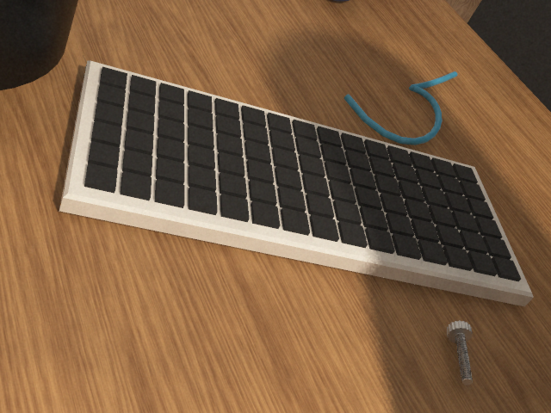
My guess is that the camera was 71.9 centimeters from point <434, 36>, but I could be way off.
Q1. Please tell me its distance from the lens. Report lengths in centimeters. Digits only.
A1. 75

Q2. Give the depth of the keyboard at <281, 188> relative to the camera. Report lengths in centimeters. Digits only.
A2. 43.4

